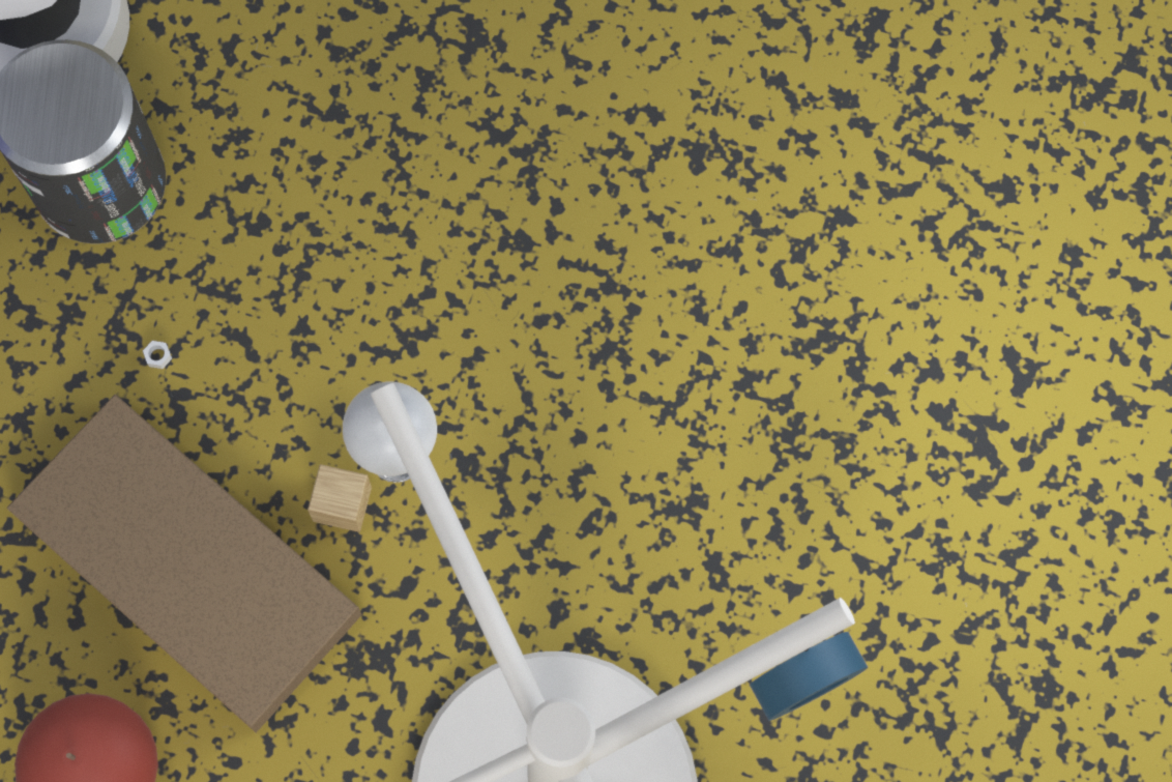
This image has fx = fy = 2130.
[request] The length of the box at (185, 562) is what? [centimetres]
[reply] 17.7
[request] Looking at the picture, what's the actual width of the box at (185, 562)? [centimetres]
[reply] 8.1
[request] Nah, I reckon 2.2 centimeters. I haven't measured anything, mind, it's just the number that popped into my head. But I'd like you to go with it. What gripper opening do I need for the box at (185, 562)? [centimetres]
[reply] 8.1
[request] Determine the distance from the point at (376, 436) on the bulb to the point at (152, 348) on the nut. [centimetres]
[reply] 24.5
